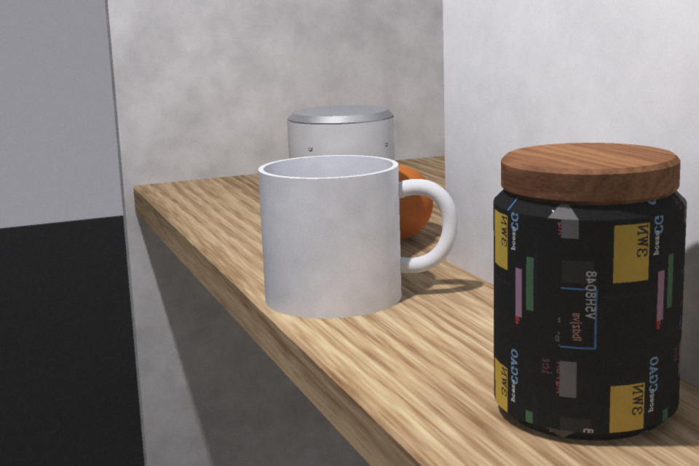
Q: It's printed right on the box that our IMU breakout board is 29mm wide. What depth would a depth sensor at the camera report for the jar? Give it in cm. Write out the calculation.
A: Actual size ≈ 8.0 cm
Edge pixels: (494, 291), (683, 291)
Size in pixels = 683 − 494 = 189 px
Focal length ≈ 1040 px
Distance from the camera = focal length × actual size ÷ size in pixels = 1040 × 8.0 ÷ 189 = 44.0 cm
